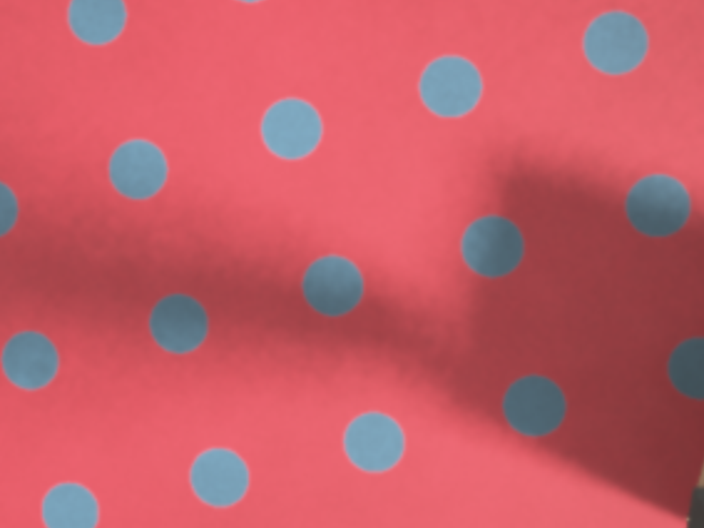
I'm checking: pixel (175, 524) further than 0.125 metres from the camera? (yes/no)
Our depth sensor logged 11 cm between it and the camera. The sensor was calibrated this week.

No.

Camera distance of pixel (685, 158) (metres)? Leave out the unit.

0.103

